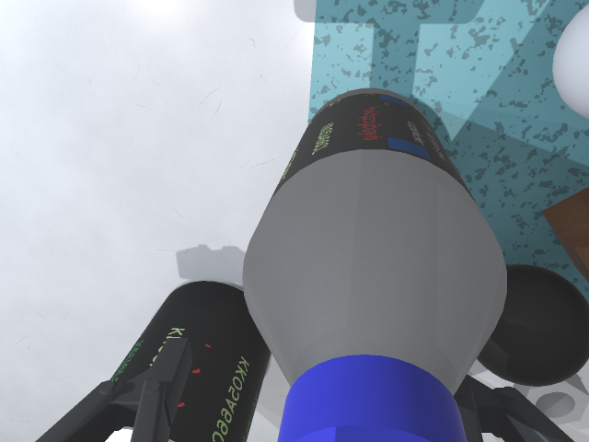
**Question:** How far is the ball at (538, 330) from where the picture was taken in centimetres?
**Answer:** 17.8 centimeters

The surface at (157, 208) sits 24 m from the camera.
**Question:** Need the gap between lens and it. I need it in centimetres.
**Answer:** 24 m can't be right. It looks like about 24.2 centimeters.

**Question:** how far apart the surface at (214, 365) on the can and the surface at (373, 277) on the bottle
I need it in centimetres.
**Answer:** 14.5 centimeters

